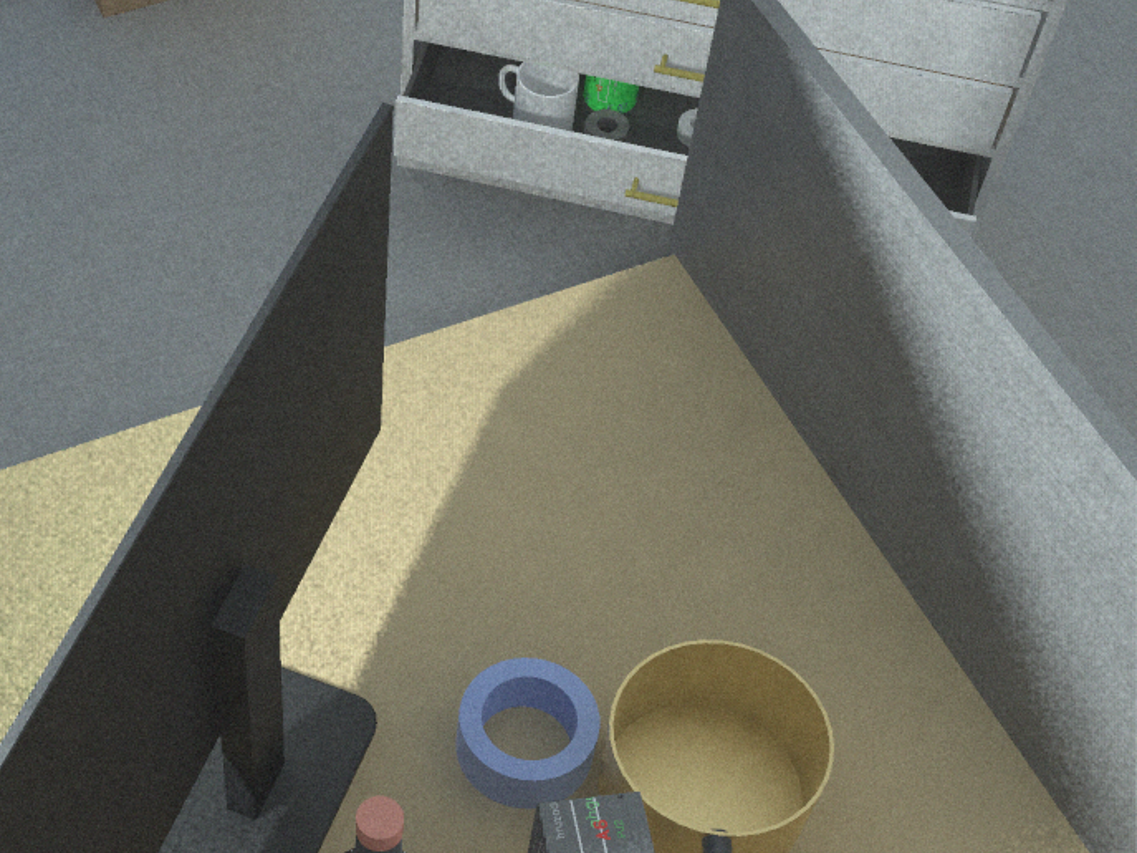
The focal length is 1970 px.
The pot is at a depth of 1.58 m.
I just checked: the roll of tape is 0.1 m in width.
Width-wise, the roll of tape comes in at 0.1 m.
